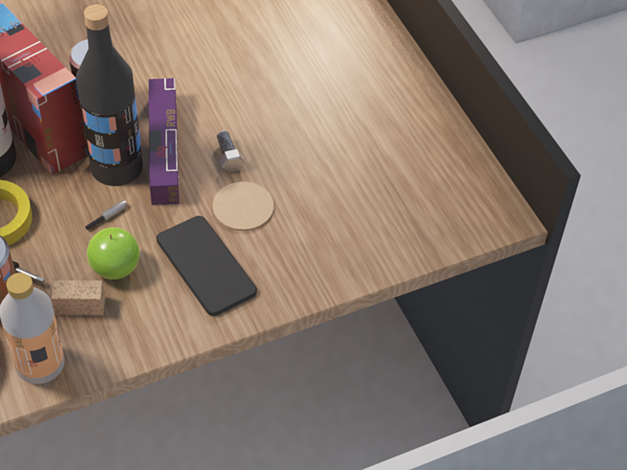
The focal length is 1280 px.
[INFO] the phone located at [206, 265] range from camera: 1.76 metres
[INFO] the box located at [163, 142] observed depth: 1.85 metres
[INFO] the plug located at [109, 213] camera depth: 1.81 metres
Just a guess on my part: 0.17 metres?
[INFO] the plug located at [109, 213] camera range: 1.81 metres
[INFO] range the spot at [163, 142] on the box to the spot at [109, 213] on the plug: 0.13 metres
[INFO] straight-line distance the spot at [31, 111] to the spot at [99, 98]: 0.13 metres
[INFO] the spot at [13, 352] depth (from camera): 1.61 metres
